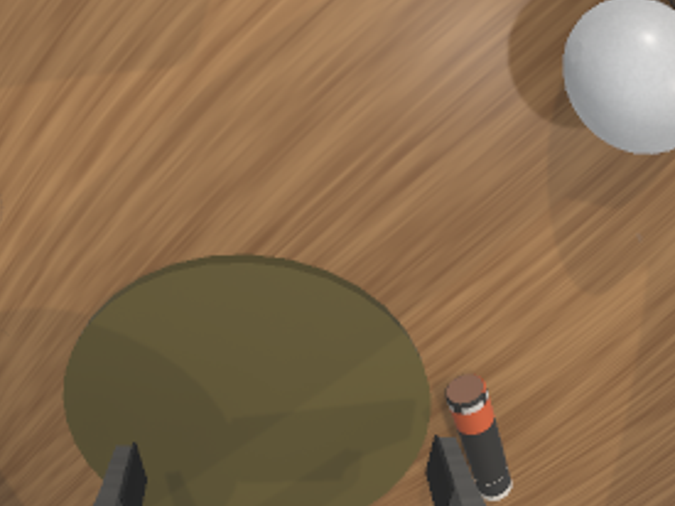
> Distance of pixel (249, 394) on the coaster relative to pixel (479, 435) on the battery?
5.9 cm
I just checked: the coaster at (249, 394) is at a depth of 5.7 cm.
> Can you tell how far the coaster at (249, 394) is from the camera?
5.7 cm
